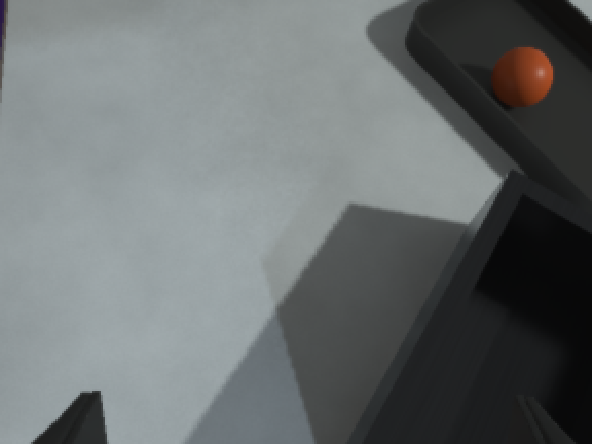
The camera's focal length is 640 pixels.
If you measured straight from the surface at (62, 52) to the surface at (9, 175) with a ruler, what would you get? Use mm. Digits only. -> 65
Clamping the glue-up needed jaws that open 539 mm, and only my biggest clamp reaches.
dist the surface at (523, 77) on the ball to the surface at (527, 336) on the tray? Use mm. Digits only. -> 114
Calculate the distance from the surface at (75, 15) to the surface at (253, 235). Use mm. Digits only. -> 135
